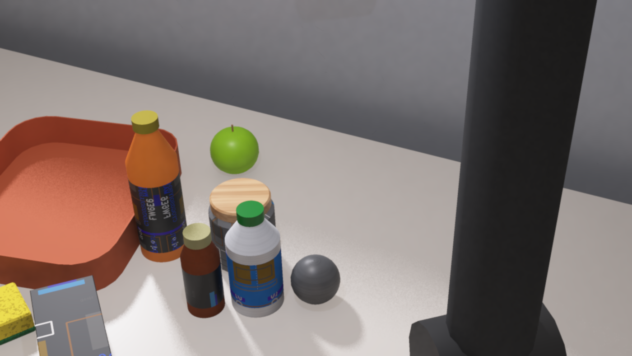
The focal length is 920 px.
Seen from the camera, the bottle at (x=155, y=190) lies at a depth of 1.057 metres.
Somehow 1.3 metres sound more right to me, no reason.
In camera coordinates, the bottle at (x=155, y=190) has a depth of 1.057 metres.
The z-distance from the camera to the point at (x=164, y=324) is 1.035 metres.
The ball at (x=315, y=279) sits 1.018 metres from the camera.
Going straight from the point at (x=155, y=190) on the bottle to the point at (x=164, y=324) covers 0.152 metres.
